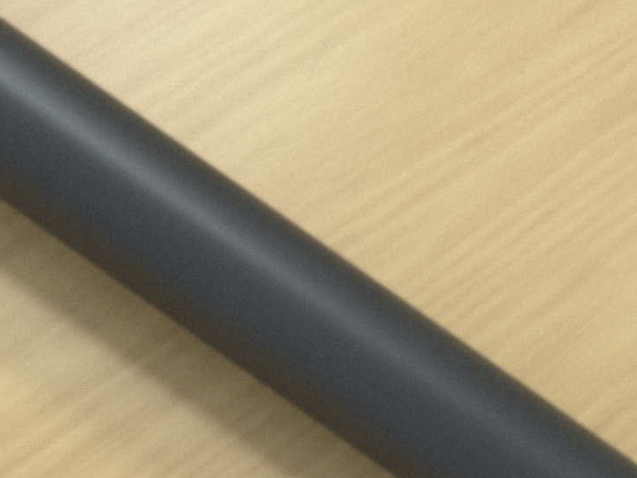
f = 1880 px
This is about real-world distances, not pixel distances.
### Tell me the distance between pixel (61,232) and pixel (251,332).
35 mm.

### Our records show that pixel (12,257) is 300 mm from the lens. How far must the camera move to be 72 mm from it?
228 mm.

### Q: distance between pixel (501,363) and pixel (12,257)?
82 mm.

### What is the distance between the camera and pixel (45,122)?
282 mm.

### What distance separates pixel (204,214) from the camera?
283 mm.

